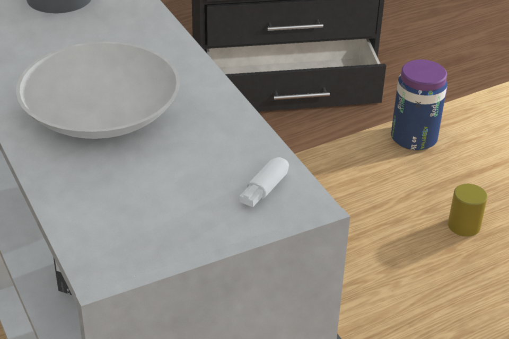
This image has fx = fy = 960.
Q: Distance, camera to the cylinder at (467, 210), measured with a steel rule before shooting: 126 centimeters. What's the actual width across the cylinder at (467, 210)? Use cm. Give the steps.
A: Depth ~ 126.0 cm (your figure)
Edge pixels: (451, 206), (483, 213)
Size in the image = sqrt((483 - 451)**2 + (213 - 206)**2) = 33 px
Actual size = depth * size in the image / focal length = 126.0 * 33 / 960 = 4.3 cm
